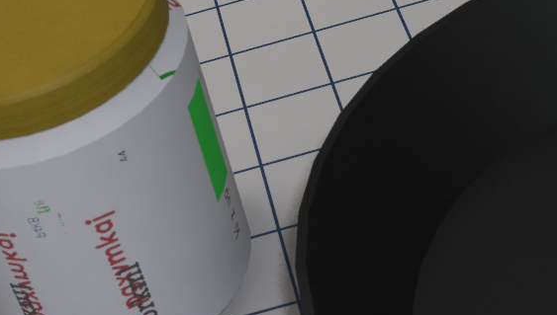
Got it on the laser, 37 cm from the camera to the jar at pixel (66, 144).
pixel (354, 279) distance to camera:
41 cm.
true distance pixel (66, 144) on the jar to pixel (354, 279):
9 cm.
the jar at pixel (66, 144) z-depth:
37 cm.
